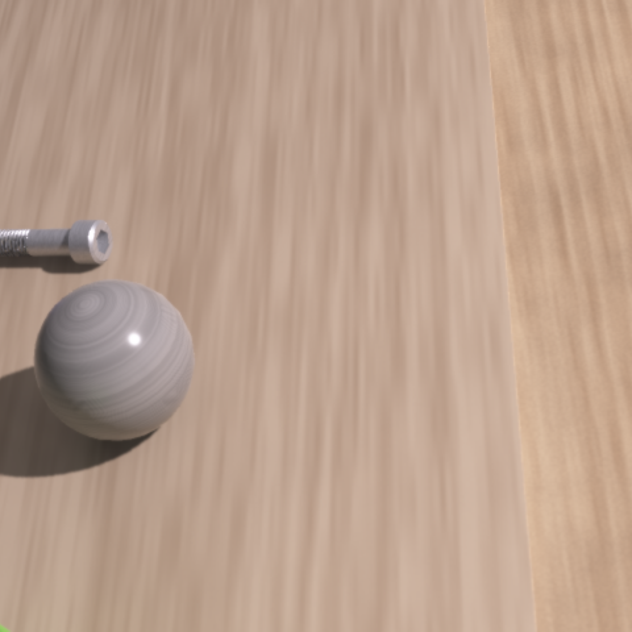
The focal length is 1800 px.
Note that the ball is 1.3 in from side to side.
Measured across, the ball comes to 1.3 in.
